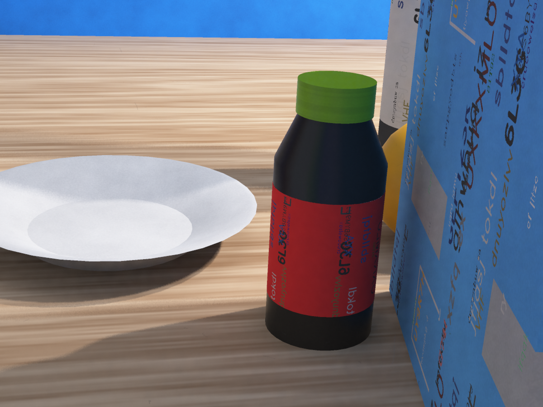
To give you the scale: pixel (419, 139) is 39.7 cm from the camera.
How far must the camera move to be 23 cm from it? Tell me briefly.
That comes to 16.7 cm.
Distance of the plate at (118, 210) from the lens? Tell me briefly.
It's 53.4 cm away.
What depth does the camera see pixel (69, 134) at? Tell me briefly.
68.9 cm.
